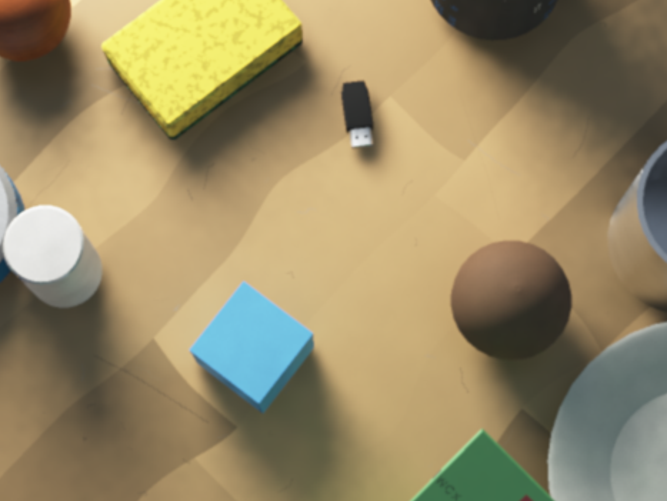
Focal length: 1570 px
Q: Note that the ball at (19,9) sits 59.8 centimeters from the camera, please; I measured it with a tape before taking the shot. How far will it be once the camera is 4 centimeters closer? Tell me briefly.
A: That comes to 55.8 centimeters.
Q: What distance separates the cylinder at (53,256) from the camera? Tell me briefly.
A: 56.8 centimeters.
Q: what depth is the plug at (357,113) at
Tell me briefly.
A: That's 62.2 centimeters.
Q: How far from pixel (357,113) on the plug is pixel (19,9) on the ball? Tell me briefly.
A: It comes to 13.7 centimeters.
